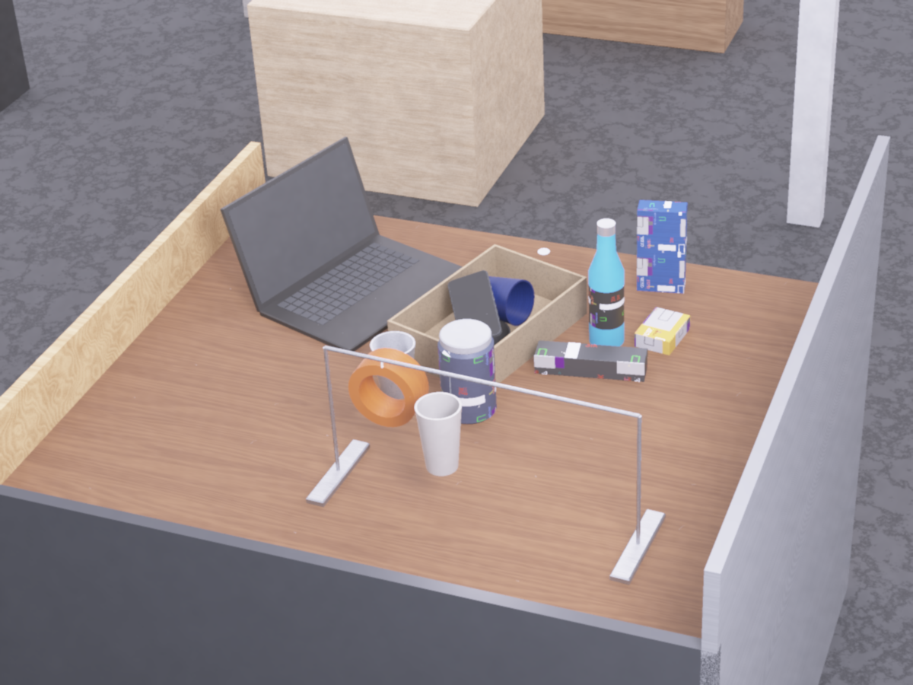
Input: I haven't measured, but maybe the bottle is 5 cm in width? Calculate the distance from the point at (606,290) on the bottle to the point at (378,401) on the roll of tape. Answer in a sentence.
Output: Taking depth into account, the point at (606,290) on the bottle and the point at (378,401) on the roll of tape are 49 cm apart.
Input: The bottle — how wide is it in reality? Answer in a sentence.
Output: Measured across, the bottle comes to 6 cm.
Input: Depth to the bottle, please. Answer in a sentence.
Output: The range from the camera to the bottle is 303 cm.
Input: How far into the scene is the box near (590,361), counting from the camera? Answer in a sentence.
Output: Measured from the camera, the box near (590,361) is 301 cm away.
